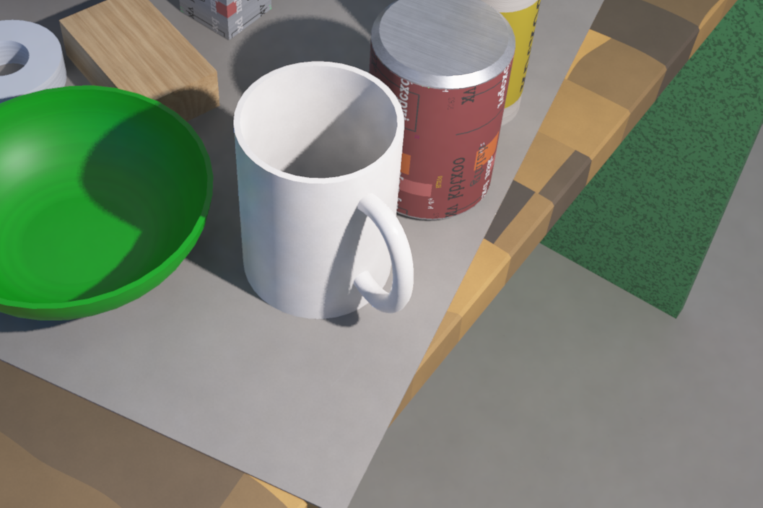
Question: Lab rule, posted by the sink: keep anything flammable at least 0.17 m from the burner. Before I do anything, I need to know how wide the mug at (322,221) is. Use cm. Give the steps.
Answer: Distance ≈ 55.2 cm
Edge pixels: (239, 195), (397, 184)
Span in pixels = √((397 − 239)² + (195 − 184)²) = 158 px
Focal length ≈ 1140 px
Real span = distance × span in pixels / focal length = 55.2 × 158 / 1140 = 7.7 cm
